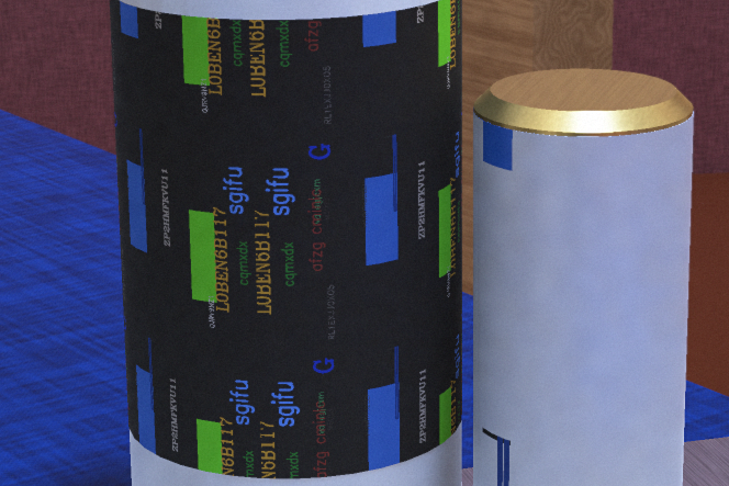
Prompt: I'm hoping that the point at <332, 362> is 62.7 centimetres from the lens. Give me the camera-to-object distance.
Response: ~56.5 centimetres

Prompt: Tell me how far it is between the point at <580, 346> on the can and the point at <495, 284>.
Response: ~2.6 centimetres

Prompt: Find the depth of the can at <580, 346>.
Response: ~55 centimetres

